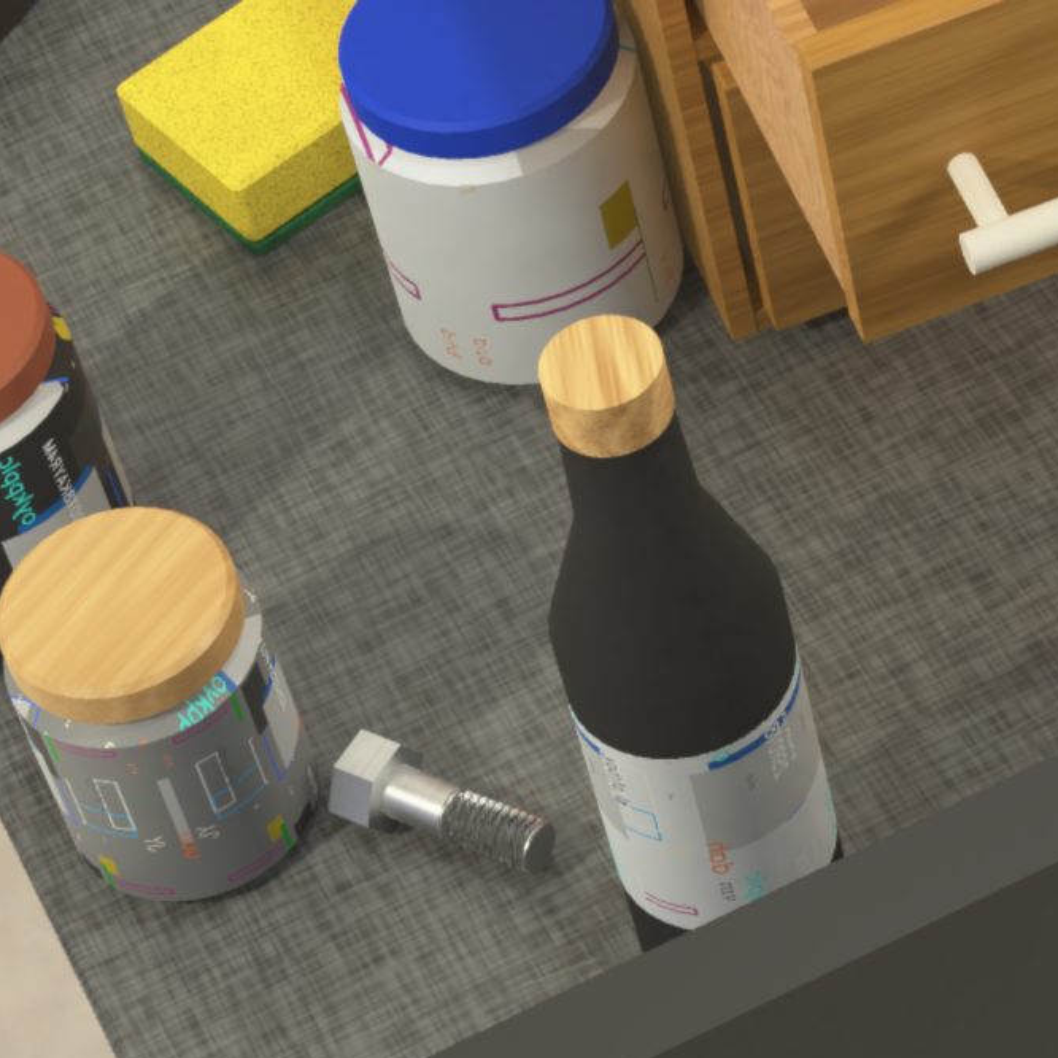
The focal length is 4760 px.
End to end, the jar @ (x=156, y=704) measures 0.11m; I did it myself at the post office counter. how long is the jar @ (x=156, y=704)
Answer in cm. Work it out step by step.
True size = 11.0 cm (from the question)
There's nothing to calculate: the length is 11.0 cm.
